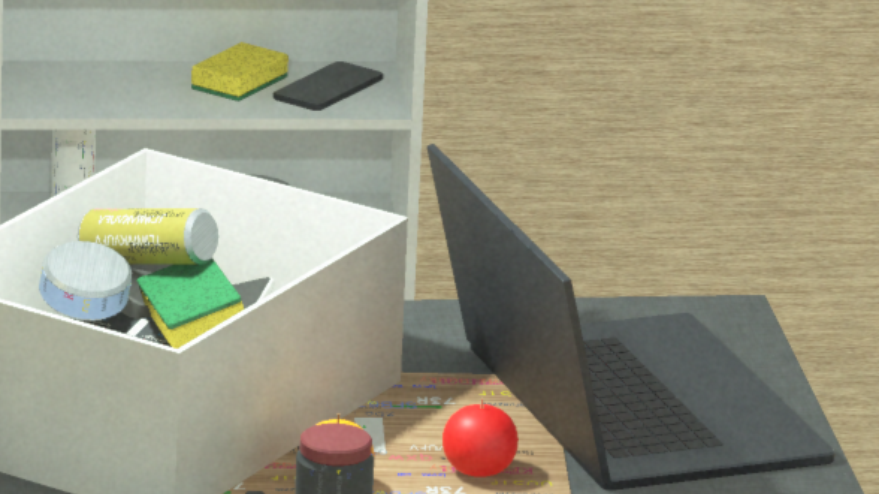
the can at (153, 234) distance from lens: 17.4 feet.
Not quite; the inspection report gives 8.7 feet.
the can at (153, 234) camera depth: 8.7 feet.
